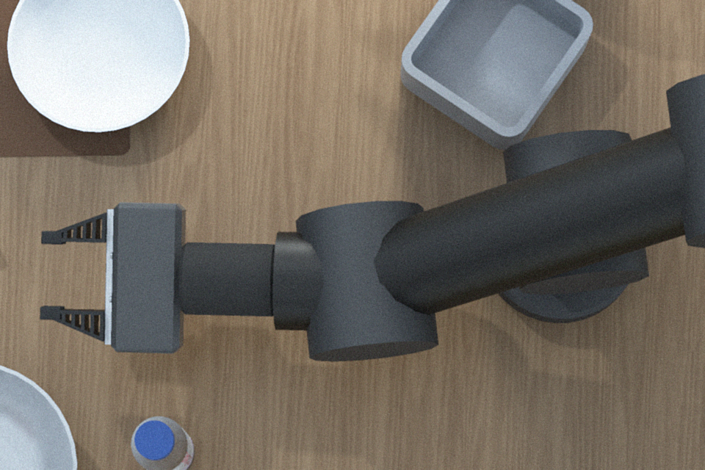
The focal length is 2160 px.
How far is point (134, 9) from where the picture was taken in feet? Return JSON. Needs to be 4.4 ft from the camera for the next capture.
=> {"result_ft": 6}
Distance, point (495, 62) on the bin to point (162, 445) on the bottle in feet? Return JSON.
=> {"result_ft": 1.5}
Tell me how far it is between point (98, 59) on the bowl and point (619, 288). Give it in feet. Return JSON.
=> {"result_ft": 1.6}
